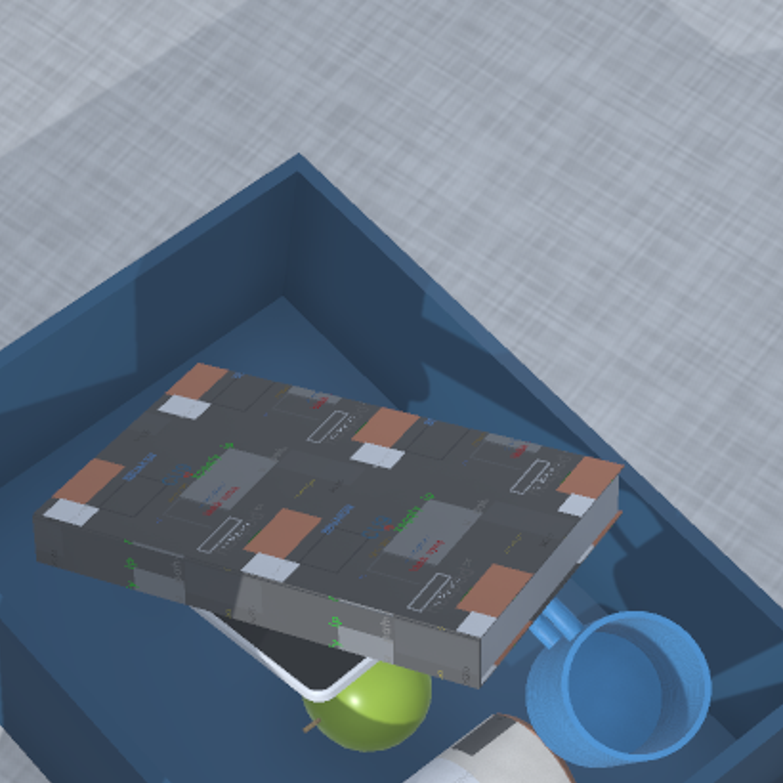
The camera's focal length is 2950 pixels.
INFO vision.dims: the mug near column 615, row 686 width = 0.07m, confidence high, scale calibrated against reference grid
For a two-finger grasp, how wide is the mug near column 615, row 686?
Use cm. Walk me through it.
Physical size ~ 7.0 cm (from the question)
No estimate is needed, so the answer is 7.0 cm.
